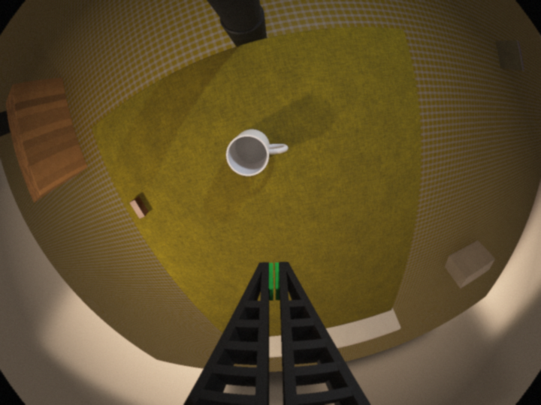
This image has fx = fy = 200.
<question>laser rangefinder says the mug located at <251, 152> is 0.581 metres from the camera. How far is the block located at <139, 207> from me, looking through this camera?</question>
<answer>Approx. 0.649 metres.</answer>
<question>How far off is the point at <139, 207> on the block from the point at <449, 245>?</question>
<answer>Approx. 3.498 metres.</answer>
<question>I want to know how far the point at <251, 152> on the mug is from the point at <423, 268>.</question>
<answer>Approx. 3.076 metres.</answer>
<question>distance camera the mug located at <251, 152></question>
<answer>0.581 metres.</answer>
